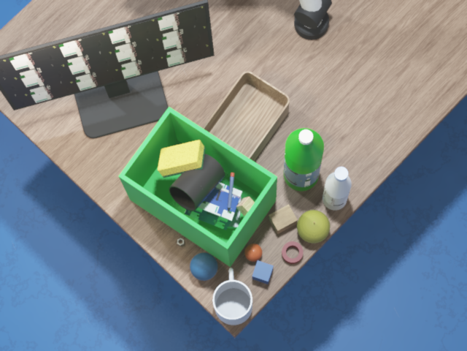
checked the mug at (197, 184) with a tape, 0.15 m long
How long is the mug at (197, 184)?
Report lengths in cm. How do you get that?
True size = 15.0 cm (your figure)
Answer: 15.0 cm
